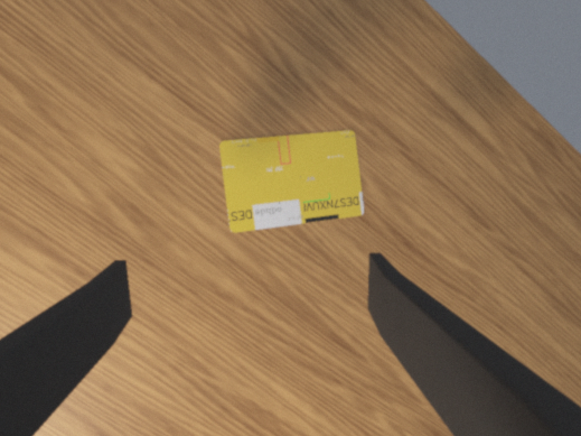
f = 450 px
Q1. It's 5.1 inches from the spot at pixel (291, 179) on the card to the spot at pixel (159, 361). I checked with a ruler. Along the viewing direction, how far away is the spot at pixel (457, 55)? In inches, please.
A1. 12 inches from the camera.

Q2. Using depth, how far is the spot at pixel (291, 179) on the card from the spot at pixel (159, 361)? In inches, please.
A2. You said it's 5.1 inches.

